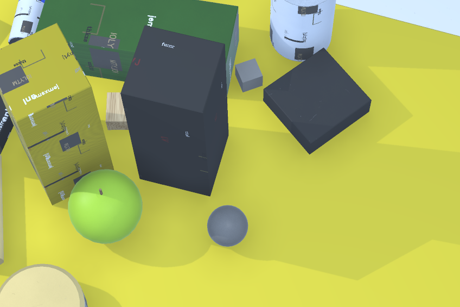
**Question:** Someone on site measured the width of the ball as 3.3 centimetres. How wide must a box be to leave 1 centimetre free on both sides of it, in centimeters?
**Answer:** Going by the figure you gave, it's 5.3 centimetres.

